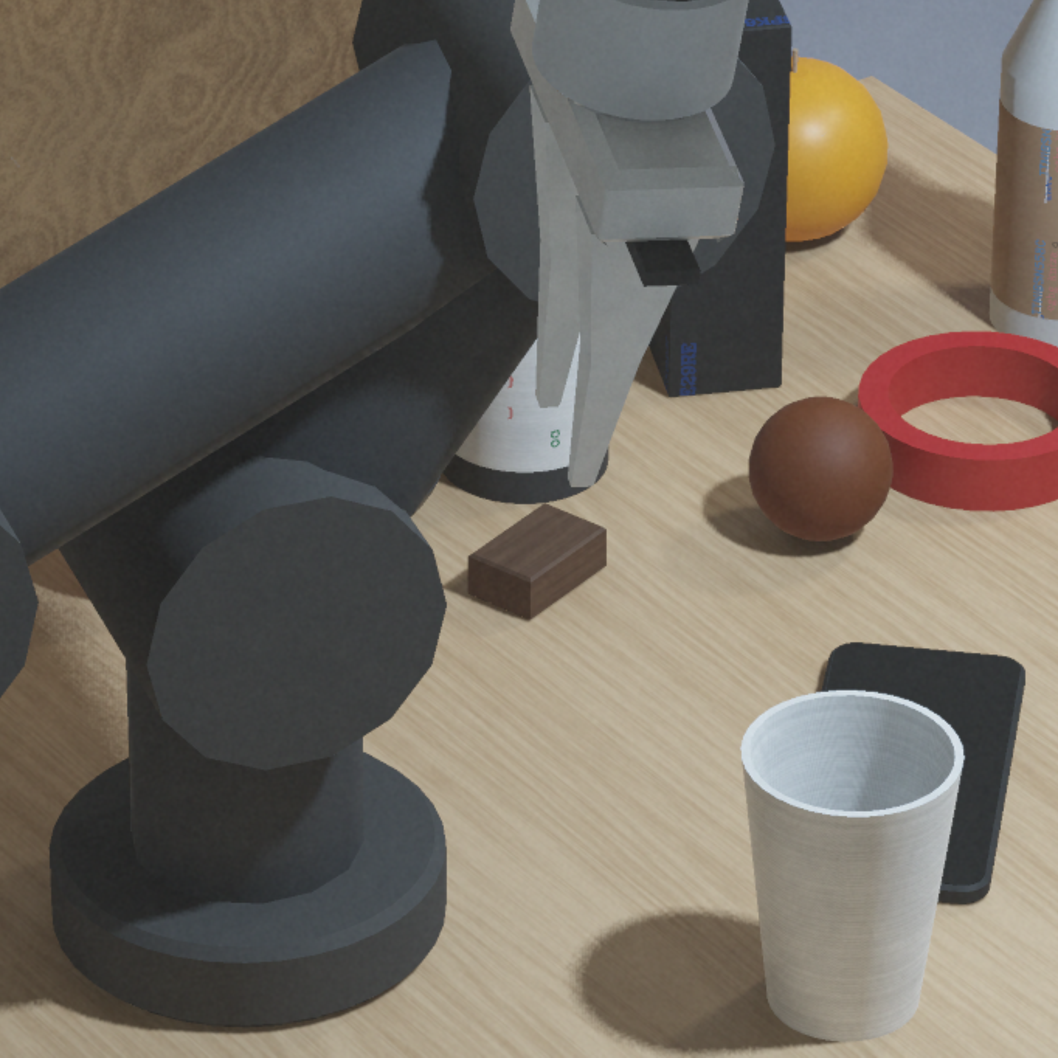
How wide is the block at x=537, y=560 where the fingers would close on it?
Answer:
3 centimeters
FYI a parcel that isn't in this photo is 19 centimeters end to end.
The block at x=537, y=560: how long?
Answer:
5 centimeters
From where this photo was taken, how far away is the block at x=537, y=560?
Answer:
250 centimeters
